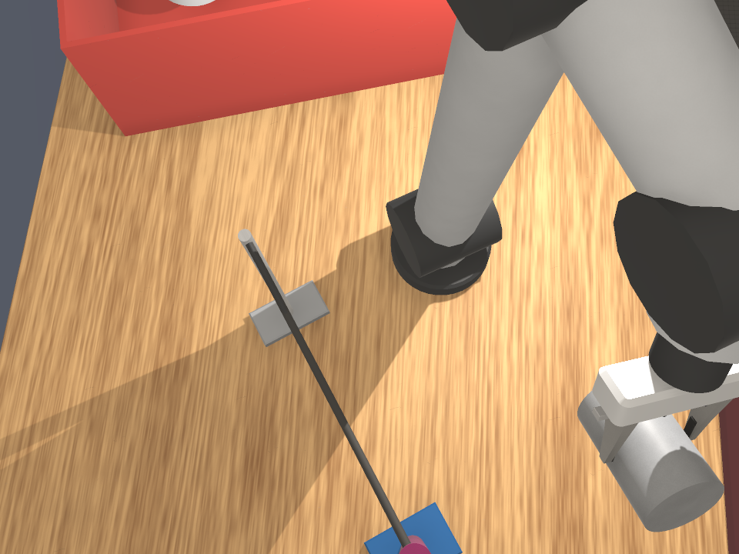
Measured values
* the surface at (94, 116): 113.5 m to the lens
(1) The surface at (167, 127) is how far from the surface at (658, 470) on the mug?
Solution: Approx. 85 cm.
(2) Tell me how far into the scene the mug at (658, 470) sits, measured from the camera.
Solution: Approx. 55 cm.
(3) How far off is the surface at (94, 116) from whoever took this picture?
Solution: I think there's been a mix-up: it looks like 113.5 cm, not 113.5 m.
